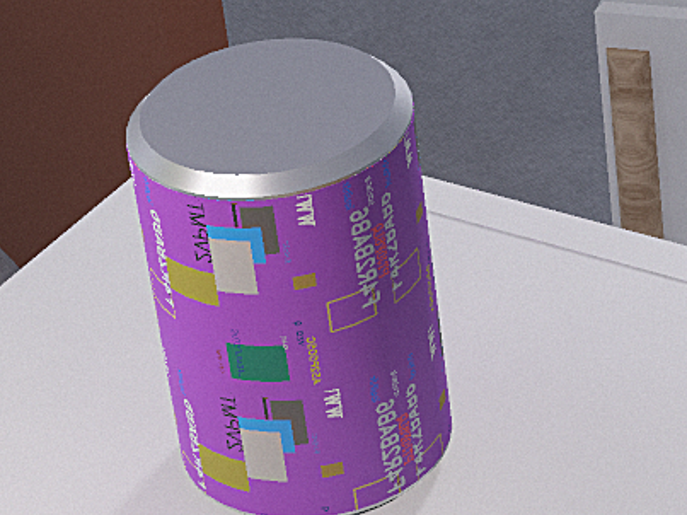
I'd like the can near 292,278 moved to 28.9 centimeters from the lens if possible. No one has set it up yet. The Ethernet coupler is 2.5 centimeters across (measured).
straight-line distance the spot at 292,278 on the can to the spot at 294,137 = 3.5 centimeters.
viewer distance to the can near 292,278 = 88.7 centimeters.
